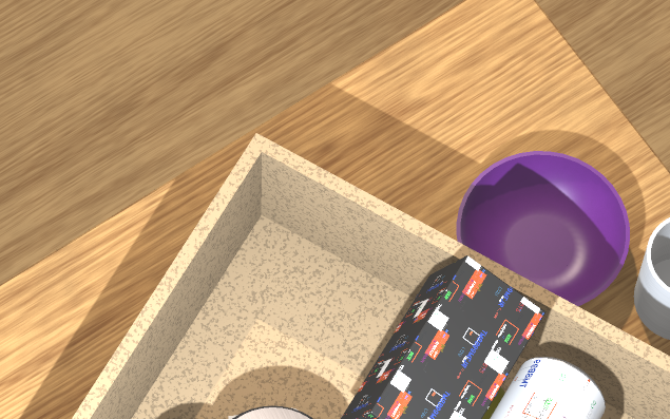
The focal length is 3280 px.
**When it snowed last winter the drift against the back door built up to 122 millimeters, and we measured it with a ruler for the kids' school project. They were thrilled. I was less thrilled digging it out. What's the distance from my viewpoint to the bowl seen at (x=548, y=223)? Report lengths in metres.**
Roughly 2.42 meters from the viewpoint.

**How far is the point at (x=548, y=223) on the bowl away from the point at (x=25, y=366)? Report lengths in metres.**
Close to 0.4 meters.

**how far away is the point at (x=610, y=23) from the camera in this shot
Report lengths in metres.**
I'd estimate 3.5 meters.

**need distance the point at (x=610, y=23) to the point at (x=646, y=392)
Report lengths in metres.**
approx 1.23 meters

